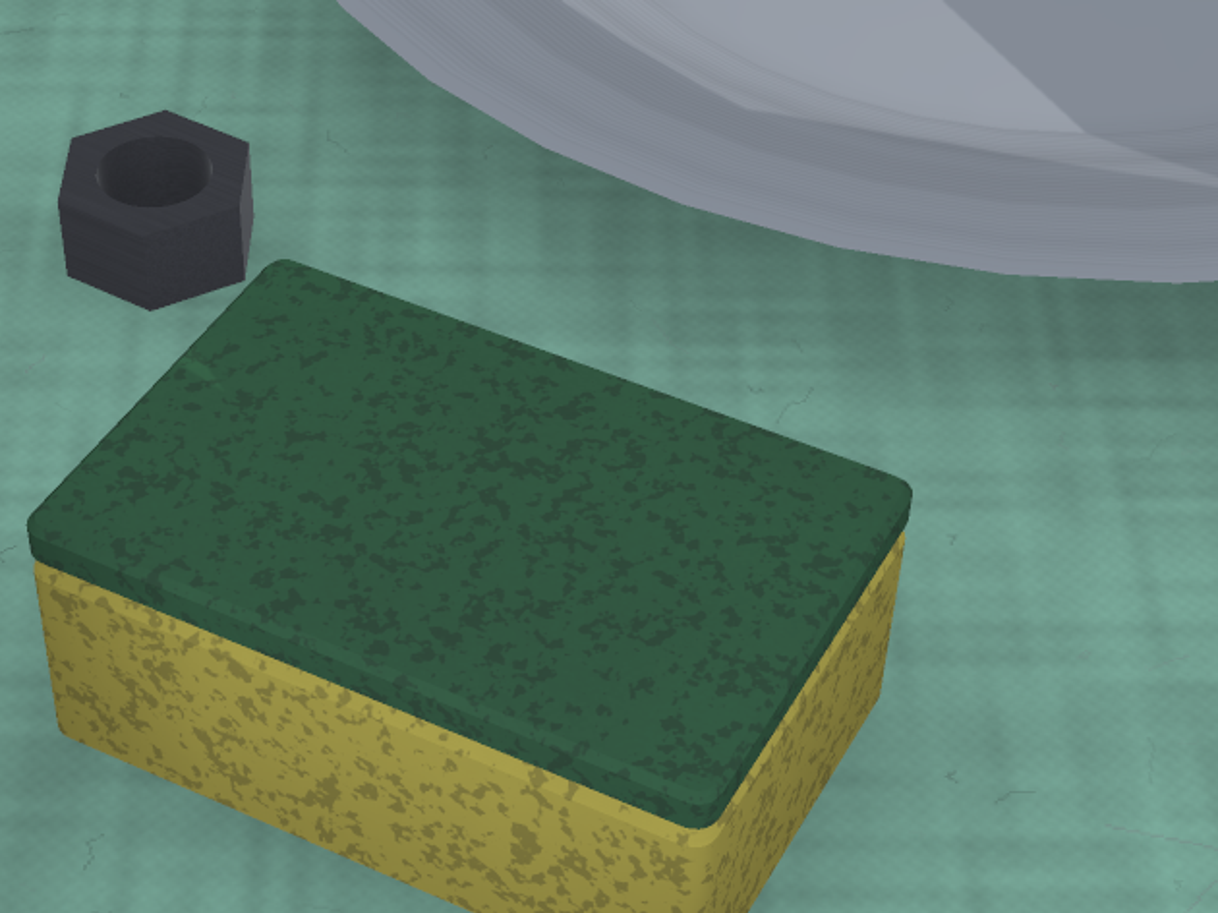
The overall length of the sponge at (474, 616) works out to 9.4 cm.
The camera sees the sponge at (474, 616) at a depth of 30.8 cm.
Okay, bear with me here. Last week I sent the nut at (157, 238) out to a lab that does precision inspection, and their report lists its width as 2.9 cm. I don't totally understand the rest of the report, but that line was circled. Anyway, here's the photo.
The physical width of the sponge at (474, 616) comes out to 7 cm.
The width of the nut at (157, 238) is 2.9 cm.
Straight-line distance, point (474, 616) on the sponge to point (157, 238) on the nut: 11.8 cm.
